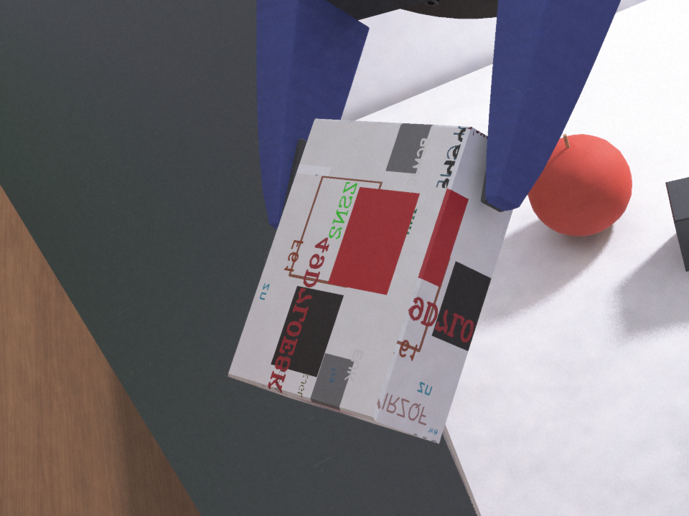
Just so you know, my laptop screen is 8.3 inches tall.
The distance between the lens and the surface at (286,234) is 15.7 inches.
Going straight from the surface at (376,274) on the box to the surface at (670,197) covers 20.9 inches.
